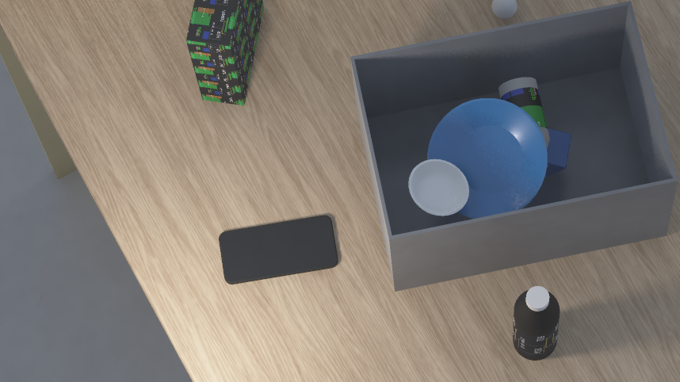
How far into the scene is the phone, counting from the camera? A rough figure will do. It's roughly 3.4 metres from the lens.
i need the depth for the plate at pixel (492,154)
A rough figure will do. Close to 3.3 metres.
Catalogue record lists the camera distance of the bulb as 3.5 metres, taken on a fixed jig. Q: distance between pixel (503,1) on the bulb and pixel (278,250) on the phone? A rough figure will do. It comes to 0.5 metres.
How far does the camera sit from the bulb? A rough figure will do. The camera is 3.5 metres from the bulb.
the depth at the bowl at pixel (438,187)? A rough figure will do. 3.3 metres.
